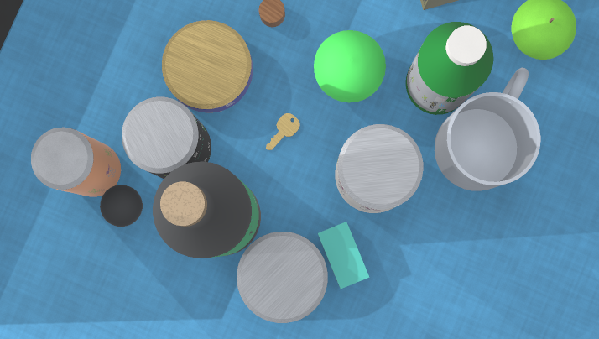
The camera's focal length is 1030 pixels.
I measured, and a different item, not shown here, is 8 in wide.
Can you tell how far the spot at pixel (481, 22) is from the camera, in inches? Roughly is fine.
40

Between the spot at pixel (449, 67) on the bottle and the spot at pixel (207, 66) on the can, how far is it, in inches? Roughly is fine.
10

